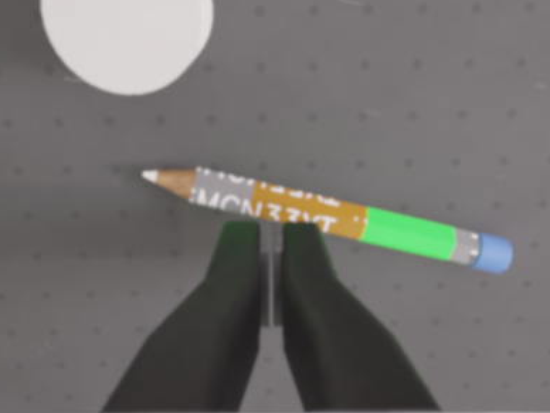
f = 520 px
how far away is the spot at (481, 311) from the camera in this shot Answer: 0.168 meters
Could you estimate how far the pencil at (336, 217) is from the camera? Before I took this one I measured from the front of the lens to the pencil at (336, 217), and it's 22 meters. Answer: 22 meters can't be right. It looks like about 0.143 meters.
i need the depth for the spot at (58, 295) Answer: 0.163 meters
